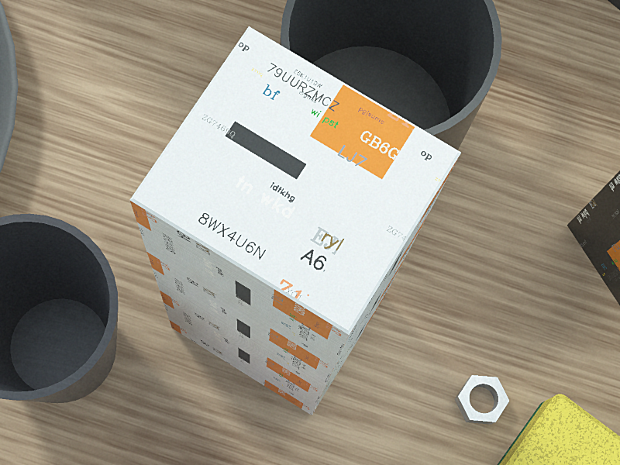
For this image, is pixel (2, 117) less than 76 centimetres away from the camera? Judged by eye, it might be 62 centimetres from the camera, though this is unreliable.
yes

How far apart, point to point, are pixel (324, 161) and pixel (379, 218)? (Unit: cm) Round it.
2 centimetres

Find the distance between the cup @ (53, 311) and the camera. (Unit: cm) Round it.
55 centimetres

